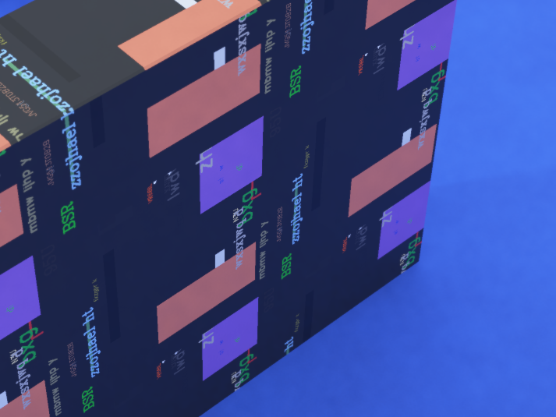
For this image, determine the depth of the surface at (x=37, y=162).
18.4 in
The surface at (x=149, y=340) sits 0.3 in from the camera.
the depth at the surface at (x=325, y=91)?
22 in
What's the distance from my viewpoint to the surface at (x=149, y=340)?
Roughly 22.6 in. The 0.3 in figure must have the wrong number or unit.
